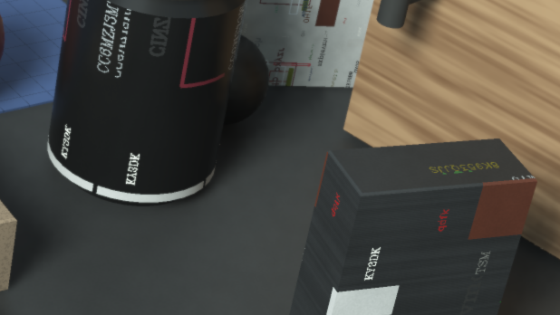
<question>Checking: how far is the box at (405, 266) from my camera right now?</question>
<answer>58 centimeters</answer>
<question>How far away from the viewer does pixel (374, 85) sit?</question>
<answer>73.5 centimeters</answer>
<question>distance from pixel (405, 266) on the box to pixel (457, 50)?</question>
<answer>14.7 centimeters</answer>
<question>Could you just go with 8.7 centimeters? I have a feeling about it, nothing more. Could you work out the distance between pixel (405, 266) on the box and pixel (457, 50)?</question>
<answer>14.7 centimeters</answer>
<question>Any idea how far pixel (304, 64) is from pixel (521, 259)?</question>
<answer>14.2 centimeters</answer>
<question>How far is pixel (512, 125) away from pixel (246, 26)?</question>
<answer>13.3 centimeters</answer>
